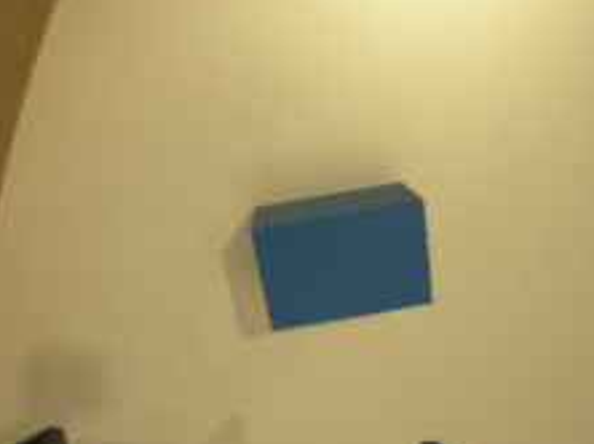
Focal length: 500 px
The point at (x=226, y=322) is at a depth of 29.3cm.
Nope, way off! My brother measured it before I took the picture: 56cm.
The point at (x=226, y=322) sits 56cm from the camera.
